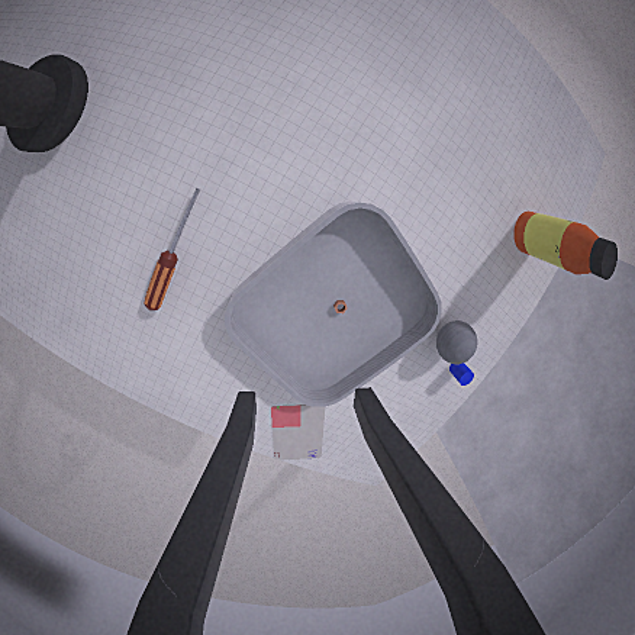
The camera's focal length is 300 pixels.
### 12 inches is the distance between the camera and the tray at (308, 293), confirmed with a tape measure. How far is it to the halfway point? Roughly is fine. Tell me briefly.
Going by the figure you gave, it's 6 inches.

